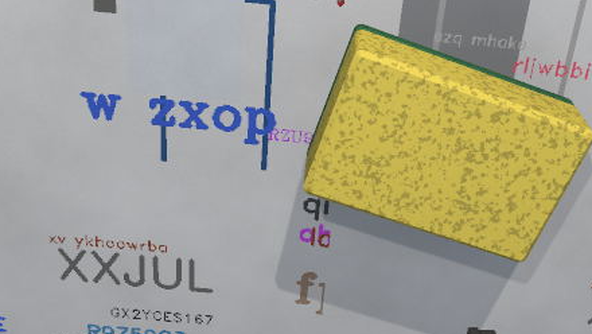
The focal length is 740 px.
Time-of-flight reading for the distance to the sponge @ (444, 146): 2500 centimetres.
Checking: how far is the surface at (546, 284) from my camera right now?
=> 31.2 centimetres
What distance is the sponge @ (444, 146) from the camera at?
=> It looks closer to 25 centimetres, so I'd double-check that 2500 centimetres.
